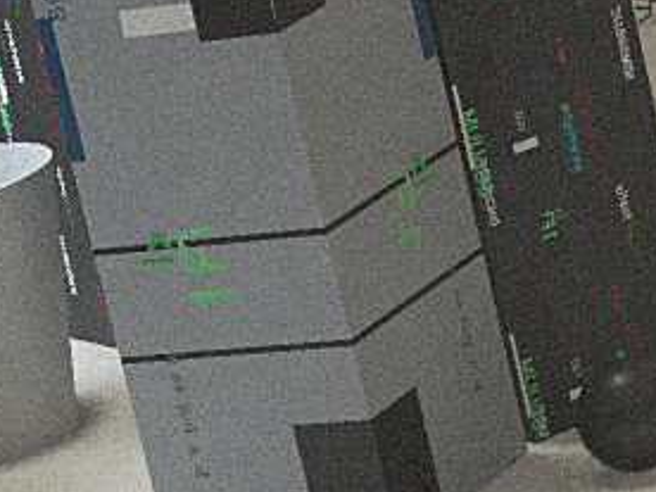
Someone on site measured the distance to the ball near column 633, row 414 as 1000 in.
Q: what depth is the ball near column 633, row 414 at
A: About 46.2 in, going by the photo. Is 1000 in a typo?
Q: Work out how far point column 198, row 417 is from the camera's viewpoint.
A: about 46.6 in
